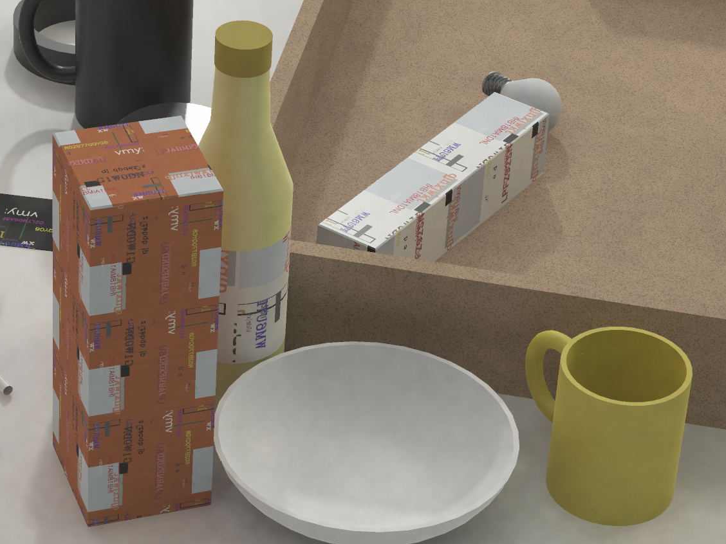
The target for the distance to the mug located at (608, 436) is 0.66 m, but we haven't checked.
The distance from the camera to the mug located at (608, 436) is 1.52 m.
